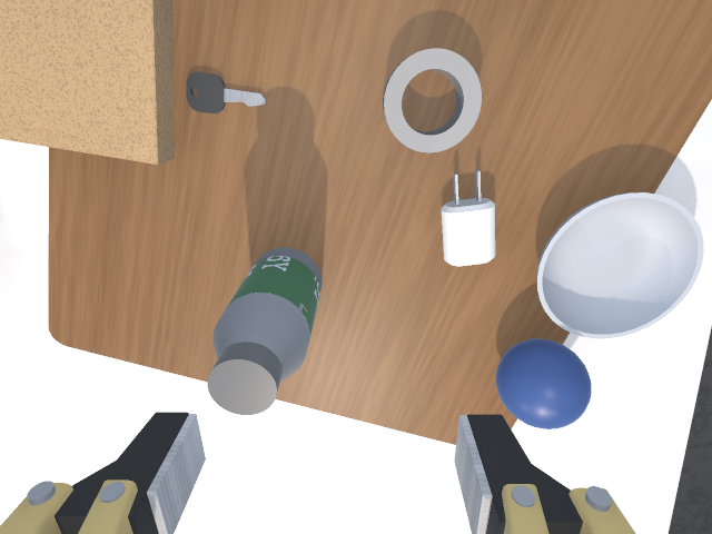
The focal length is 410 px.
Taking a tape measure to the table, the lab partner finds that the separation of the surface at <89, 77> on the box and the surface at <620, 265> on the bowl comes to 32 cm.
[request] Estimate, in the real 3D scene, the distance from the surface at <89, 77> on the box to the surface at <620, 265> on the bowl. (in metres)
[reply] Using the given value, 0.32 meters.
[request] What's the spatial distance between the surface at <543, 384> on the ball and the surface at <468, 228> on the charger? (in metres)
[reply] Straight line: 0.102 meters.
